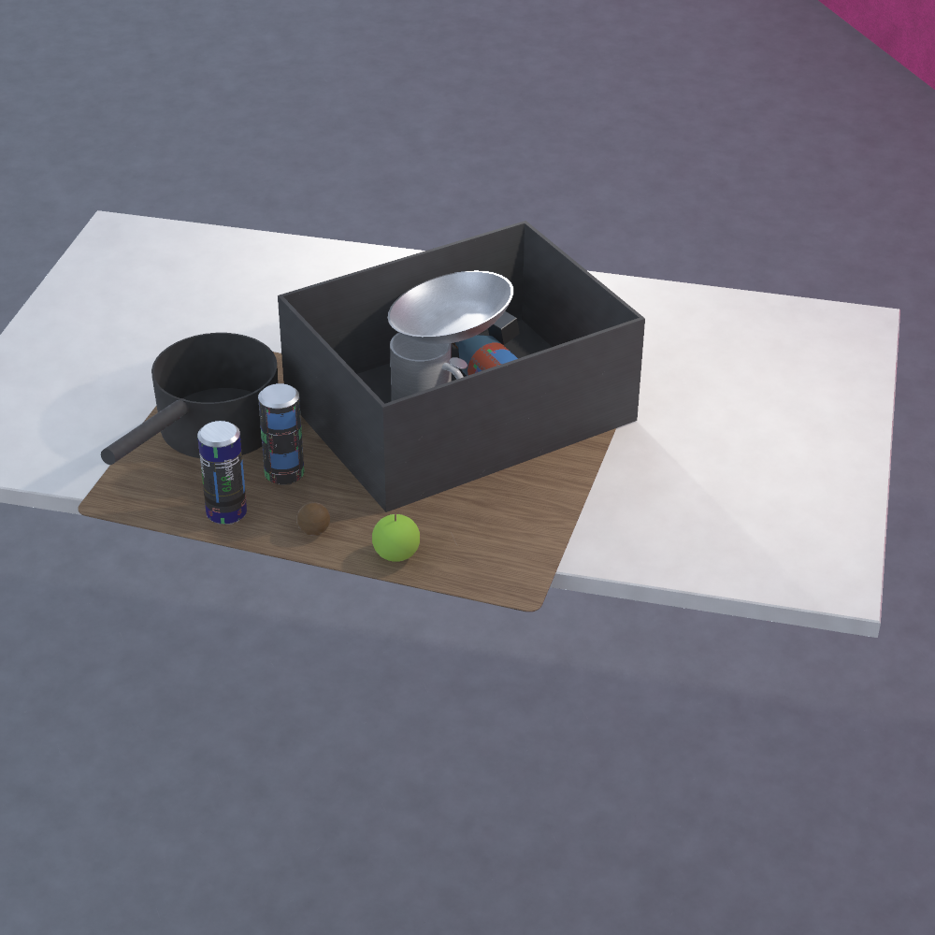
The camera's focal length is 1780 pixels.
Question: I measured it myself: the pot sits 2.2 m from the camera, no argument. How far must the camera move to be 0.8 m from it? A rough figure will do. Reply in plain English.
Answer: Going by the figure you gave, it's 1.4 m.

